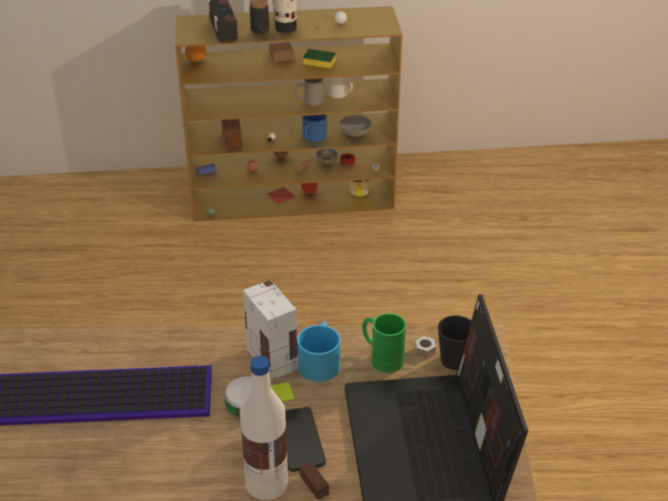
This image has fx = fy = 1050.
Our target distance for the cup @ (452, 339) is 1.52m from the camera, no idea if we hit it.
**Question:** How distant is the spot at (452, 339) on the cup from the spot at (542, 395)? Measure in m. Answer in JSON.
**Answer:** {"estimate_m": 1.36}

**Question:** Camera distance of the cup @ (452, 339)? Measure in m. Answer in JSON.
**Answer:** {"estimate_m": 2.04}

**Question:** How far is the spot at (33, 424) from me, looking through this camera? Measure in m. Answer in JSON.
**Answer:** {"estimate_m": 1.99}

